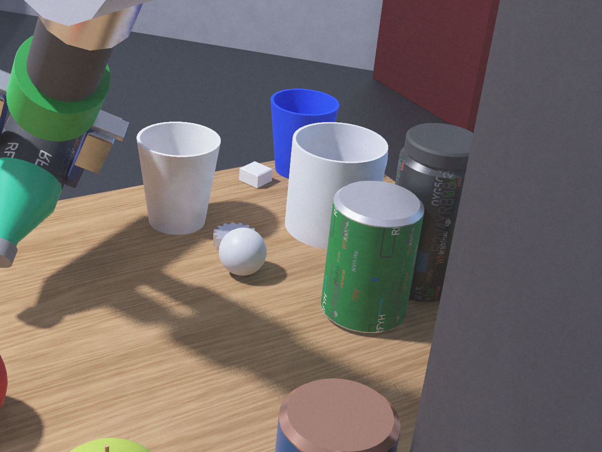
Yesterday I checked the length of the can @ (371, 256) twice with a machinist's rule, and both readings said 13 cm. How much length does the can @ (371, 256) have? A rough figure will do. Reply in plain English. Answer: It's 13 cm long.
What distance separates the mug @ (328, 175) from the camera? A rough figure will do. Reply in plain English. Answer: That's 86 cm.
